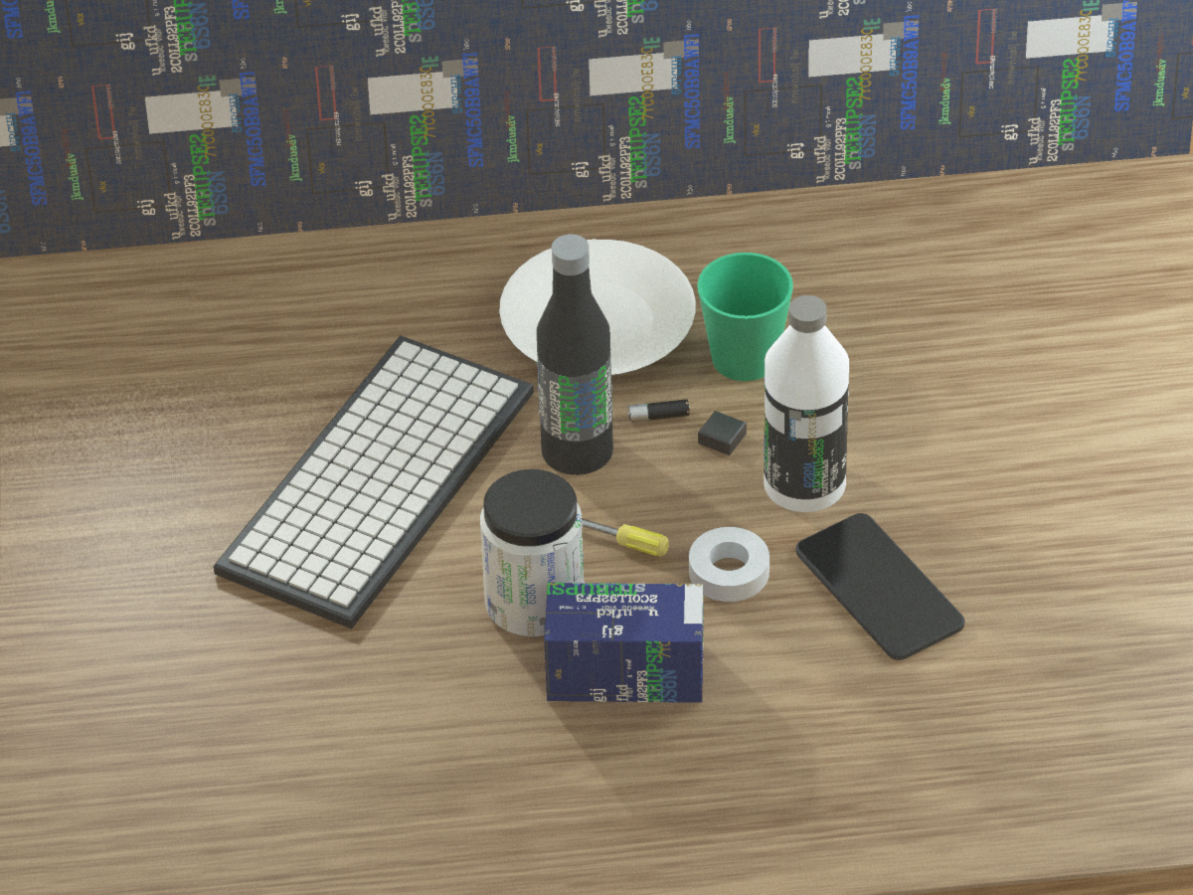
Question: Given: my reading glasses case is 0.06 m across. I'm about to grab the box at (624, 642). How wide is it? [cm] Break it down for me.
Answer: Depth ≈ 353.3 cm
Opposite edges: (544, 641), (703, 643)
Apparent span = √((703 − 544)² + (643 − 641)²) = 159 px
Focal length ≈ 4540 px
Real span = depth × apparent span ÷ focal length = 353.3 × 159 ÷ 4540 = 12.4 cm
